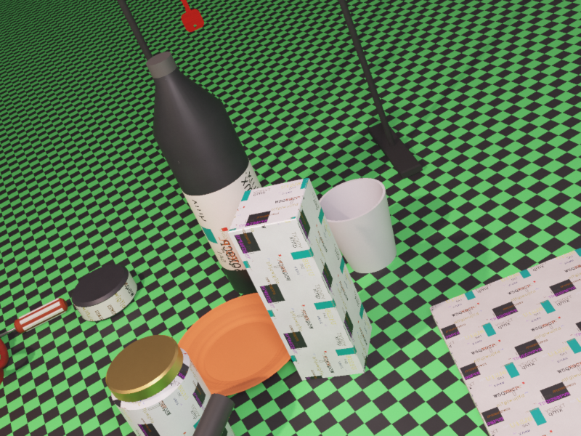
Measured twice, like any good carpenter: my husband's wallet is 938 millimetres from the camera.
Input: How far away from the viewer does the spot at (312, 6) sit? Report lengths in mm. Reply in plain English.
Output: The camera sees the spot at (312, 6) at a depth of 1832 millimetres.
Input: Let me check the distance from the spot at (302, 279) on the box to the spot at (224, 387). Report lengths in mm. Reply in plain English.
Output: Straight-line distance, the spot at (302, 279) on the box to the spot at (224, 387): 182 millimetres.
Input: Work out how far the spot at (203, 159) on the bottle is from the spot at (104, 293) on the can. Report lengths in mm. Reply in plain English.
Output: Going straight from the spot at (203, 159) on the bottle to the spot at (104, 293) on the can covers 279 millimetres.
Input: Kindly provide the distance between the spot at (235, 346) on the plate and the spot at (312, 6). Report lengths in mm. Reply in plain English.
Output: As the crow flies, the spot at (235, 346) on the plate to the spot at (312, 6) is 1060 millimetres.
